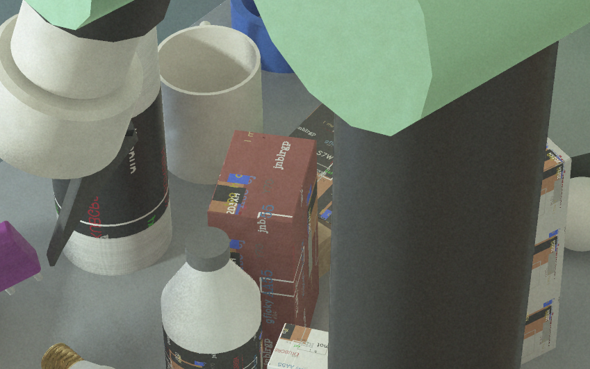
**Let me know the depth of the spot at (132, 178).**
Around 171.7 centimeters

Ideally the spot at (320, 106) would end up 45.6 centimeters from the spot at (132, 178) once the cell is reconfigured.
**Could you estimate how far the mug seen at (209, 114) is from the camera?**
Around 180 centimeters

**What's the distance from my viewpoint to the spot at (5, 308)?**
Around 175.7 centimeters

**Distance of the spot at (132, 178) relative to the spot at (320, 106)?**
Around 21.2 centimeters

